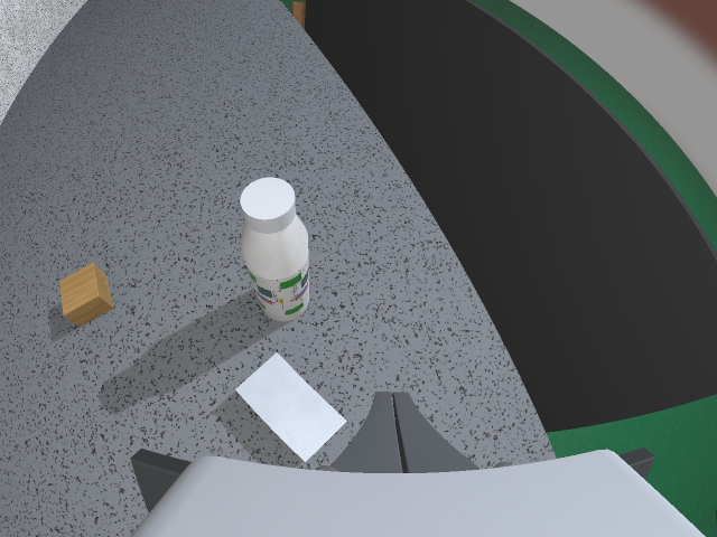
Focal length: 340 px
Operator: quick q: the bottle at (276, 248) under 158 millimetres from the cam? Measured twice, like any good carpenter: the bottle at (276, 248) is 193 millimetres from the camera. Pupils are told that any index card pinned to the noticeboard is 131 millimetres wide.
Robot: no
